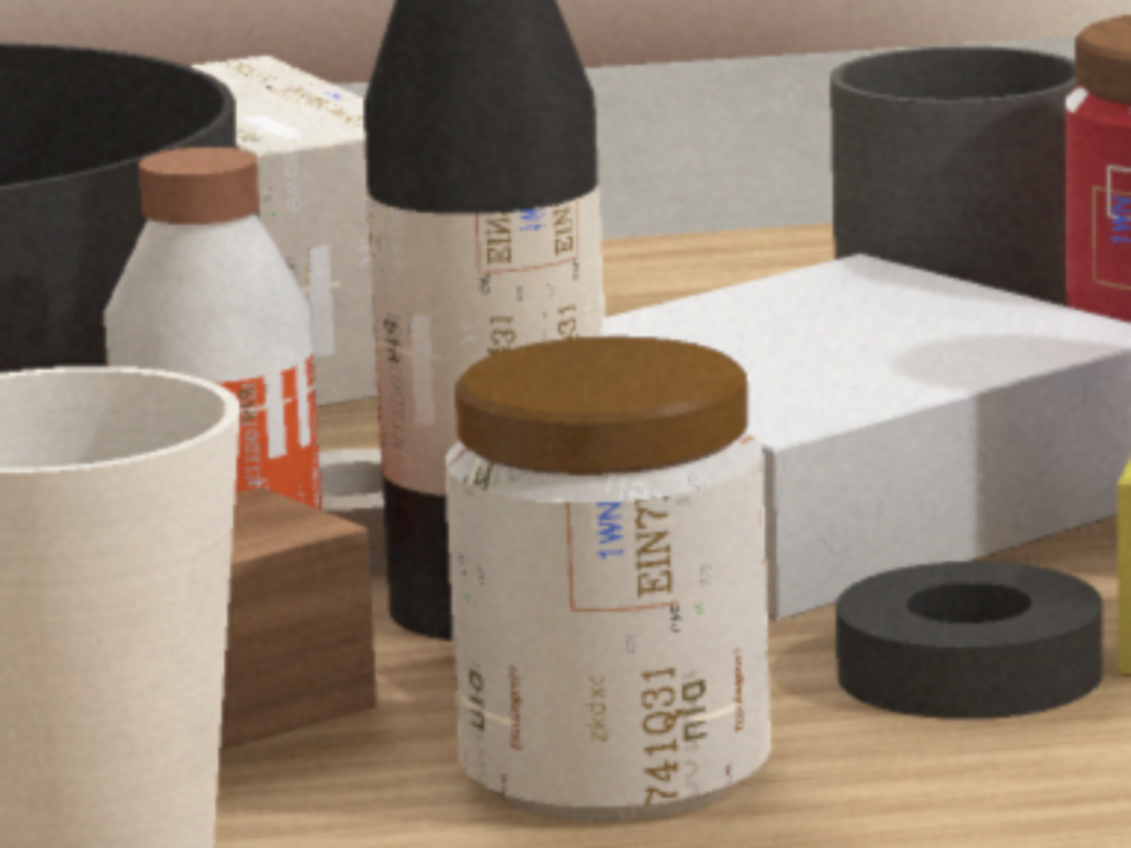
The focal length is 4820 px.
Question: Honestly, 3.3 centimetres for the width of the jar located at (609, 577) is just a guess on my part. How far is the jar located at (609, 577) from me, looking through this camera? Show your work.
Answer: Actual size ~ 7.3 cm
Edge pixels: (452, 583), (762, 574)
Size in the image = sqrt((762 - 452)**2 + (583 - 574)**2) = 310 px
Distance = focal length * actual size / size in the image = 4820 * 7.3 / 310 = 113.5 cm
